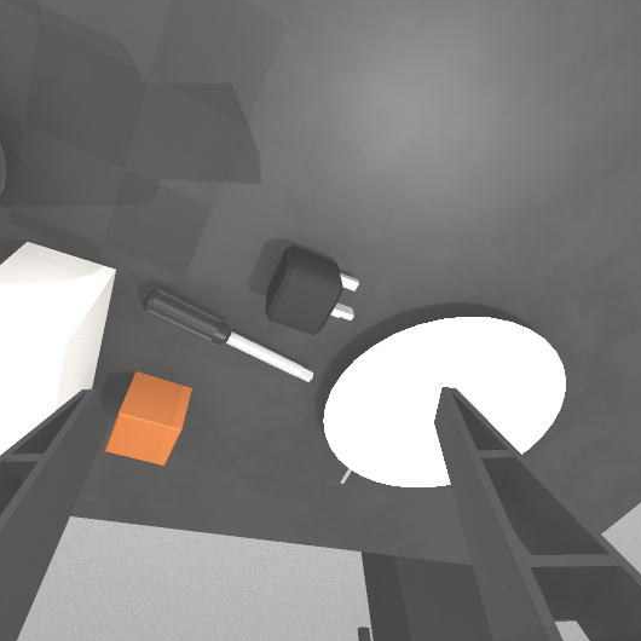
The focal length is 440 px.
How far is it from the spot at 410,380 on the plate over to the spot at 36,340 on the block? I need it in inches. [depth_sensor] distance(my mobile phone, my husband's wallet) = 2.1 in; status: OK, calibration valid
9.4 in
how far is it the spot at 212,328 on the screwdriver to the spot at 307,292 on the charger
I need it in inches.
2.9 in
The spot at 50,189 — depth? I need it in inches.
9.2 in
